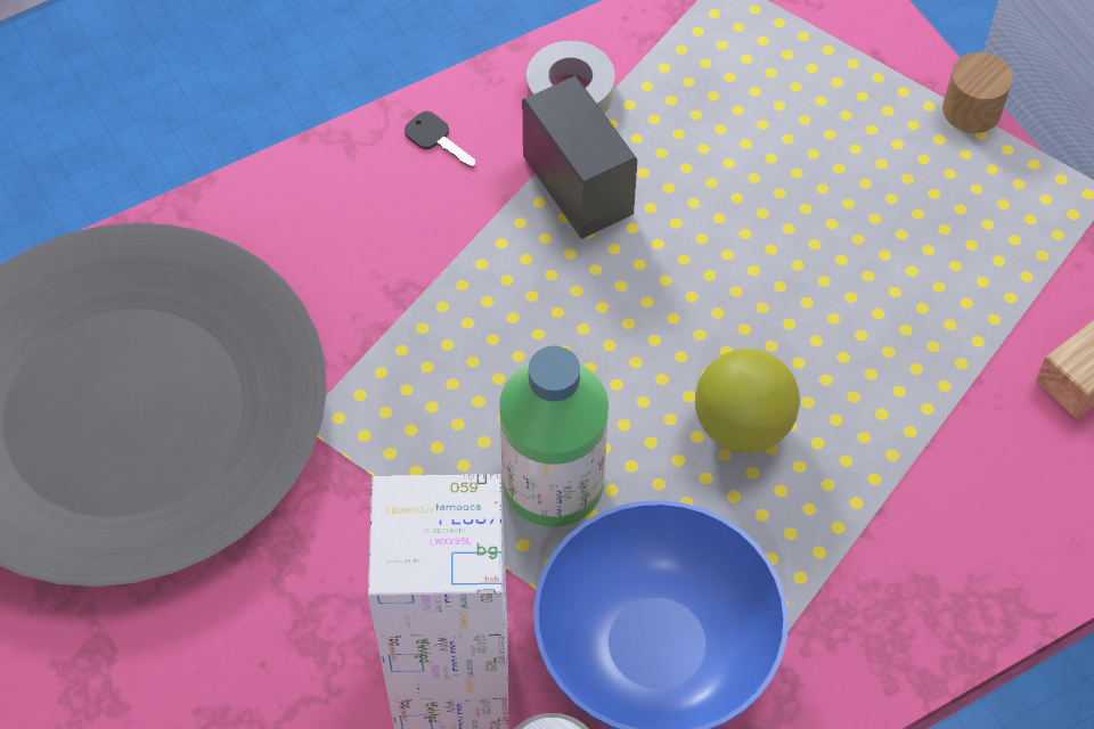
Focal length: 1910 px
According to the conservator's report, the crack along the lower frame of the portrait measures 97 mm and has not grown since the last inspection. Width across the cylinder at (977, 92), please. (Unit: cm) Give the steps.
Distance from the camera ≈ 134.0 cm
Endpoints: (949, 83), (1005, 101)
Span in pixels = √((1005 - 949)² + (101 - 83)²) = 59 px
Physical span = distance from the camera · span in pixels / focal length = 134.0 · 59 / 1910 = 4.1 cm
